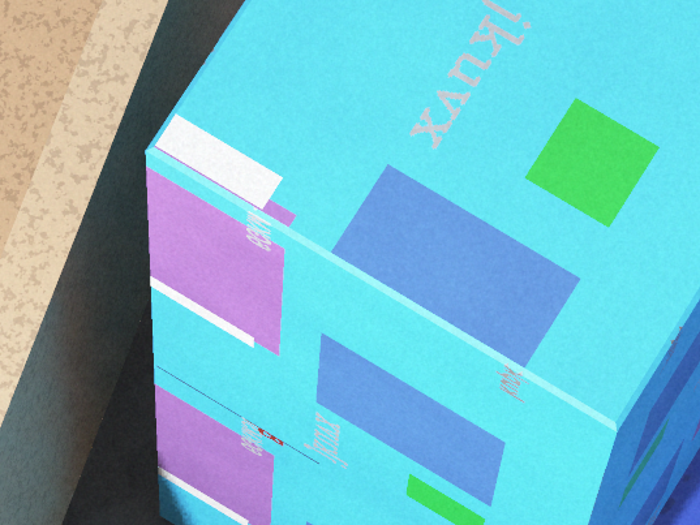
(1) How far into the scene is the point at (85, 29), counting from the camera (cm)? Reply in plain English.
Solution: Along the camera's viewing axis, the point at (85, 29) is 86.4 centimetres out.
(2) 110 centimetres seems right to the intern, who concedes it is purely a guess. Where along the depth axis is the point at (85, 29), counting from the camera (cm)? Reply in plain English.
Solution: The camera is separated from the point at (85, 29) by 86.4 centimetres.
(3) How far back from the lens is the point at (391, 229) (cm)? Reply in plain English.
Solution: The range from the camera to the point at (391, 229) is 64.7 centimetres.
